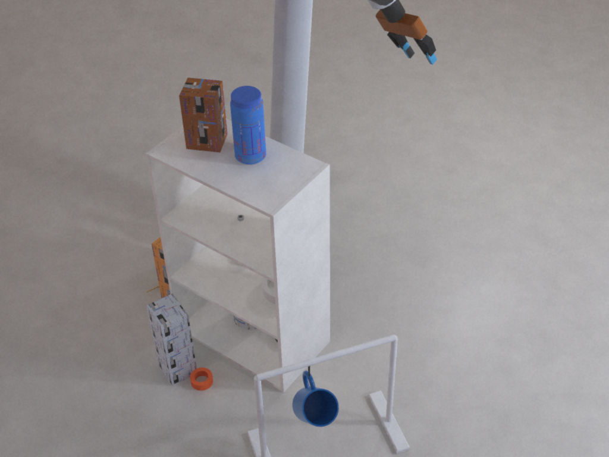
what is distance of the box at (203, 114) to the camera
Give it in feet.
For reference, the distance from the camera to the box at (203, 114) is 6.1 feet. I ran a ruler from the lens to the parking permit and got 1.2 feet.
6.1 feet
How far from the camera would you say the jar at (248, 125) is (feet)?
6 feet
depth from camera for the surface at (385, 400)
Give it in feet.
7 feet
